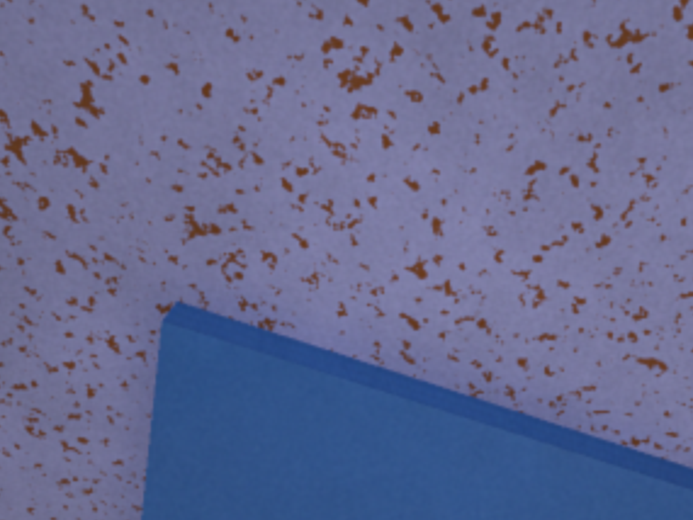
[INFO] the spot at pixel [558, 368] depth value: 4.3 inches
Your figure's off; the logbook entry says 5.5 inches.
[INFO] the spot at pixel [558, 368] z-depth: 5.5 inches
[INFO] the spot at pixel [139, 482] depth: 7.3 inches
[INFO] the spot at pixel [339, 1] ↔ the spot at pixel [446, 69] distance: 0.7 inches
